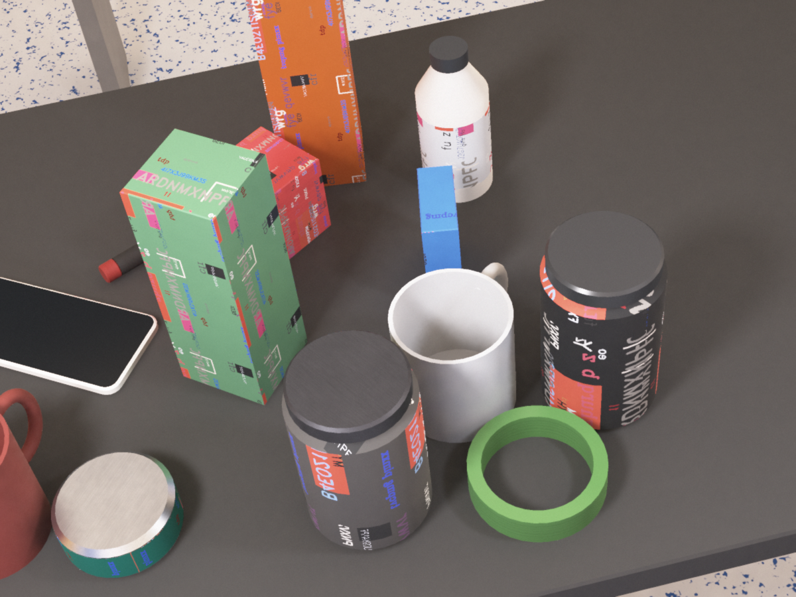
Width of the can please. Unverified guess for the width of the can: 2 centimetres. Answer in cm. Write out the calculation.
Depth ≈ 86.7 cm
Opposite edges: (60, 543), (175, 486)
Apparent span = √((175 − 60)² + (543 − 486)²) = 128 px
Focal length ≈ 1290 px
Physical span = depth × apparent span ÷ focal length = 86.7 × 128 ÷ 1290 = 8.6 cm
